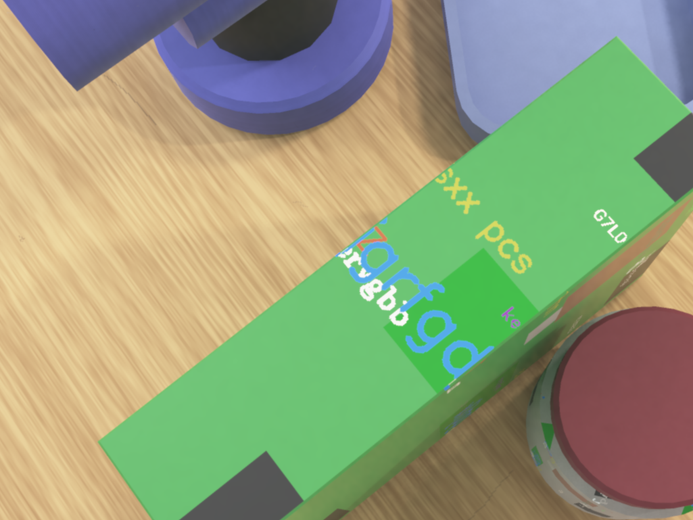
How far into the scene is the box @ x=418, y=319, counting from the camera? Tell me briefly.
Roughly 12.6 in from the viewpoint.
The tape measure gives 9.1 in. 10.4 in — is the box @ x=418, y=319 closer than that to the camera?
Yes
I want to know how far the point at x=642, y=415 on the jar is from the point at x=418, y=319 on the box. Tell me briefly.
3 in
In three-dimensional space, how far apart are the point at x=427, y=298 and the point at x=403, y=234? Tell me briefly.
0.6 in
